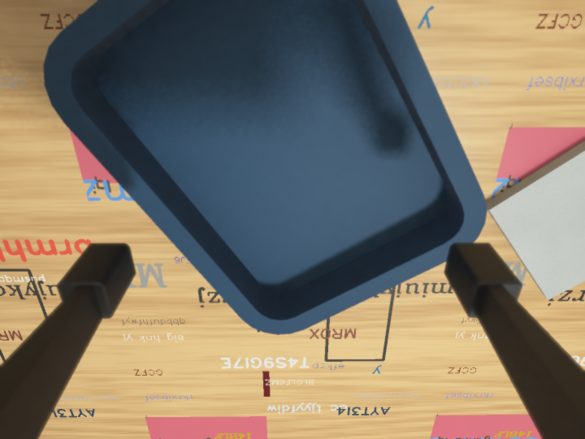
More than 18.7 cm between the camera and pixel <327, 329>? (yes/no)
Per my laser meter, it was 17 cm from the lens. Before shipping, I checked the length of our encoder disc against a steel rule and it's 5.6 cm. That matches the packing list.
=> No.
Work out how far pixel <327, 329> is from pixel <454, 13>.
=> It comes to 12.3 cm.
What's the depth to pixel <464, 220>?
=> Depth: 12.5 cm.
